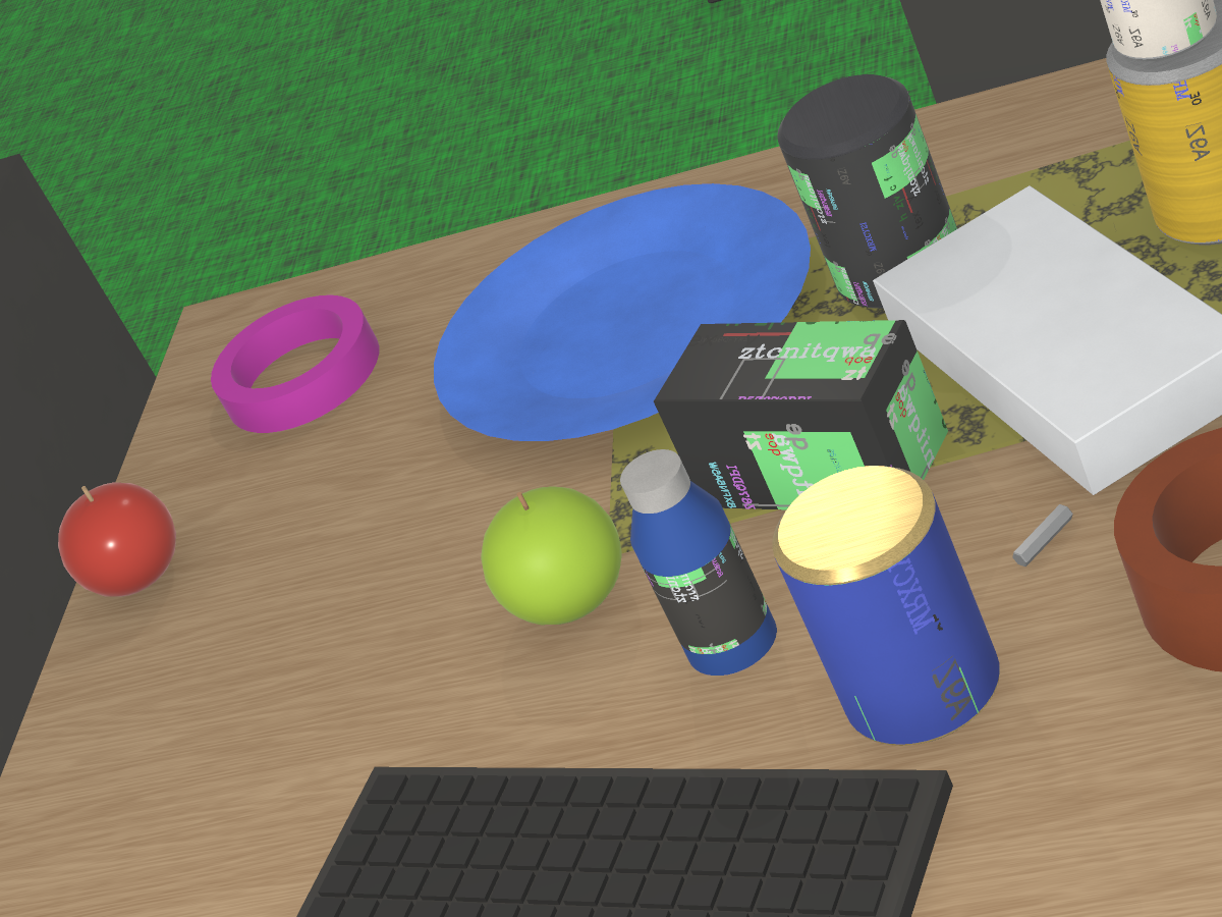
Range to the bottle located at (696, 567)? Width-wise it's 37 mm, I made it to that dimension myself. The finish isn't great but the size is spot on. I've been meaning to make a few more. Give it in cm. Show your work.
True size = 3.7 cm (from the question)
Edges: (650, 582), (737, 540)
Size in the image = √((737 - 650)² + (582 - 540)²) = 97 px
Focal length ≈ 2560 px
Distance = focal length · true size / size in the image = 2560 · 3.7 / 97 = 97.6 cm
